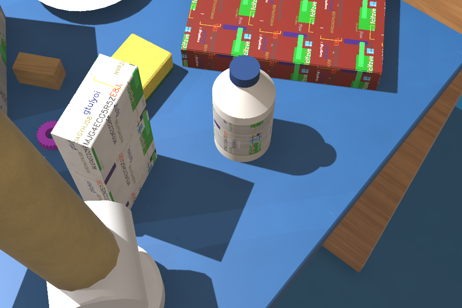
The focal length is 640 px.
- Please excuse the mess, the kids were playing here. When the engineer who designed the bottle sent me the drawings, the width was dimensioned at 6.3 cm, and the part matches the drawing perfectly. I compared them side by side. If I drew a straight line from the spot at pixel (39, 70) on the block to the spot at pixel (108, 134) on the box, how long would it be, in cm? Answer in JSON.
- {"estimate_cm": 23.5}
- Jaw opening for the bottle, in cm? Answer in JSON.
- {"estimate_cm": 6.3}
